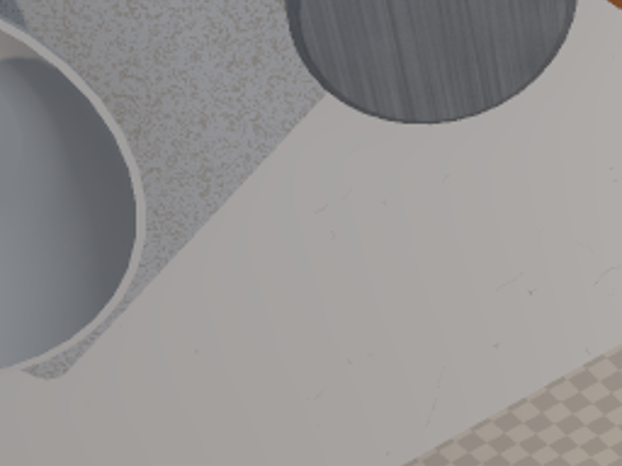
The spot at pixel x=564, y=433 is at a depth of 1.477 meters.
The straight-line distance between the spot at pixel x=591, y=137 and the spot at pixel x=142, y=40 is 0.16 meters.
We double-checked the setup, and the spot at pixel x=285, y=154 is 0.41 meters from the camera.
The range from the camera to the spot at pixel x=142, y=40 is 0.377 meters.
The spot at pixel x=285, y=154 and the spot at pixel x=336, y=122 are 0.022 meters apart.
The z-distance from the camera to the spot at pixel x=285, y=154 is 0.41 meters.
